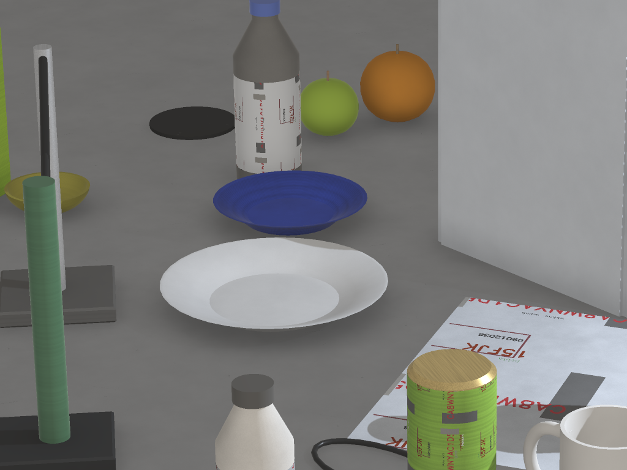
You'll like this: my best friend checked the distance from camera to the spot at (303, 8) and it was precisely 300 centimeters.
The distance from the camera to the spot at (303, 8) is 300 centimeters.
